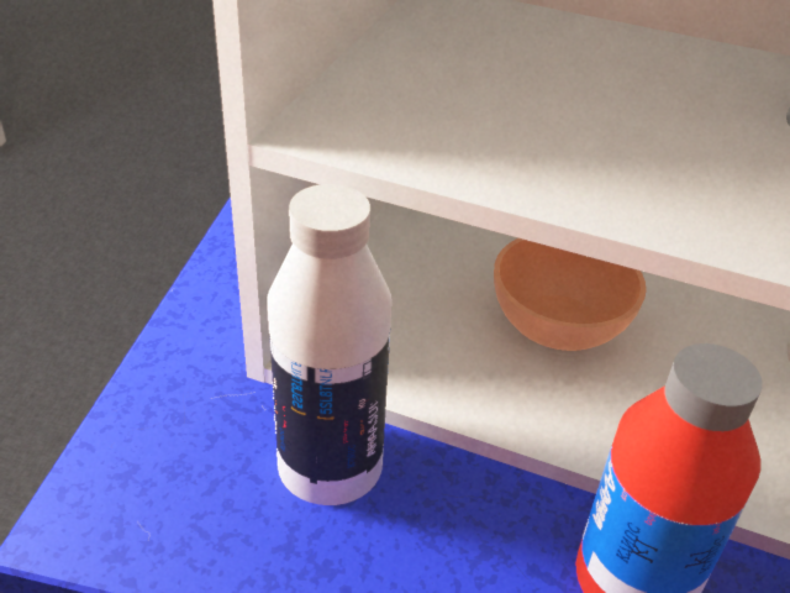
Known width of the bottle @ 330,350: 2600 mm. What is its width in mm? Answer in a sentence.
I think there's been a mix-up: it looks like 48 mm, not 2600 mm.
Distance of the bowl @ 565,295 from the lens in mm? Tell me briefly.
Close to 509 mm.
